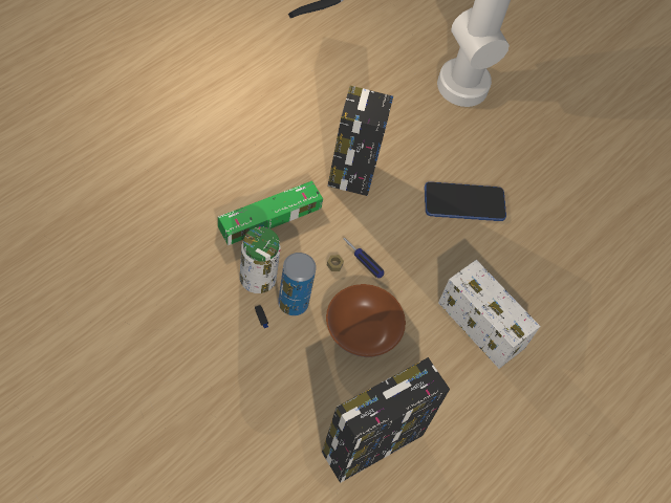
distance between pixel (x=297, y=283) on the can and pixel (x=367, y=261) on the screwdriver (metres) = 0.2
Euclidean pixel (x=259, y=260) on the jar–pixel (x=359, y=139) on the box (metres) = 0.28
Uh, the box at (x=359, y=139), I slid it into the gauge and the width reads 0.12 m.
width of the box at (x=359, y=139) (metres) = 0.12
